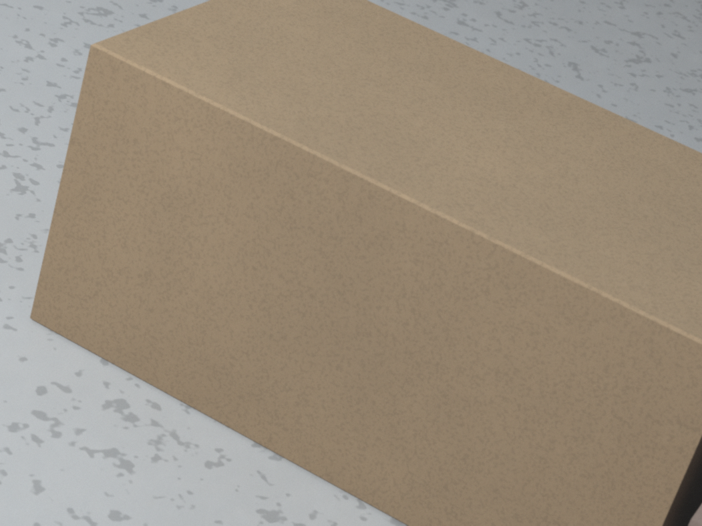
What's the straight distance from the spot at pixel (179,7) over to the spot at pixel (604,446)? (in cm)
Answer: 40.9 centimetres or so.
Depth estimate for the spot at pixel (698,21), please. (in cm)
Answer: Depth: 103.7 centimetres.
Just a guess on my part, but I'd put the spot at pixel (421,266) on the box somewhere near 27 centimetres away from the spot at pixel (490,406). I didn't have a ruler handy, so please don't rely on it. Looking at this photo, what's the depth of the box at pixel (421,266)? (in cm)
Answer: Estimated at 50.8 centimetres.
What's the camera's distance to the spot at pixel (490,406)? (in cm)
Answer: It's roughly 51.2 centimetres from the lens.
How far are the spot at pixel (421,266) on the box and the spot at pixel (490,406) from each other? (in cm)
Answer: Just about 4.4 centimetres.
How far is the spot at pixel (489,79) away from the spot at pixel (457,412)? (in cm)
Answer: My estimate is 13 centimetres.
